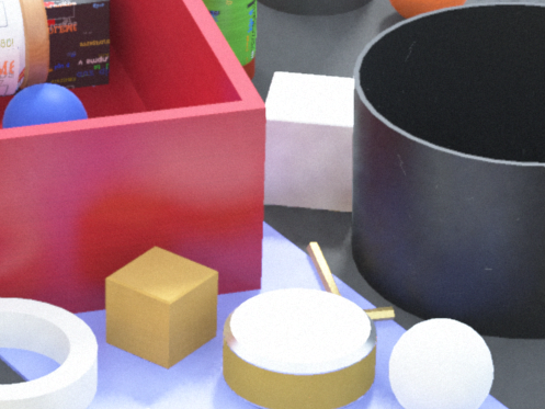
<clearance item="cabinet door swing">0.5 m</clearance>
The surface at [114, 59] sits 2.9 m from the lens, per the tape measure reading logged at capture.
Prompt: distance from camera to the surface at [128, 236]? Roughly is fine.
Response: 2.6 m.

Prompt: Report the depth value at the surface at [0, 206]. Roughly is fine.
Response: 2.5 m.

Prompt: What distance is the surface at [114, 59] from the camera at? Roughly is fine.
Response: 2.9 m.

